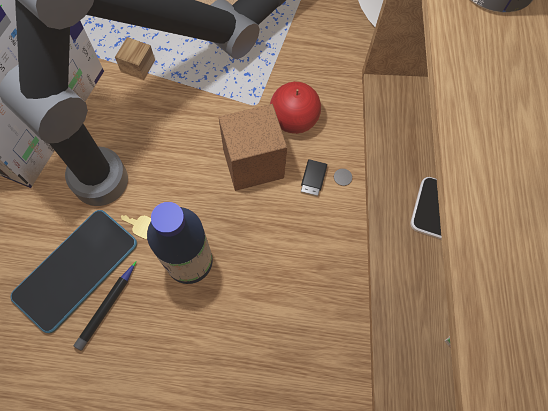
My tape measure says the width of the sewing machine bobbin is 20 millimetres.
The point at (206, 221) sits 652 millimetres from the camera.
